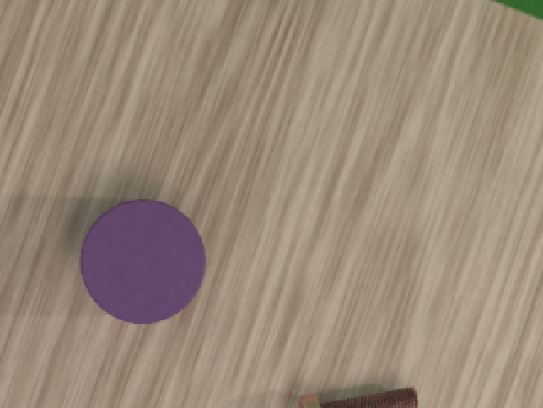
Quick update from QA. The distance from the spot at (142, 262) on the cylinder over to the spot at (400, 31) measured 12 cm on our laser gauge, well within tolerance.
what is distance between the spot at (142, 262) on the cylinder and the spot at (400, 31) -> 12 cm.
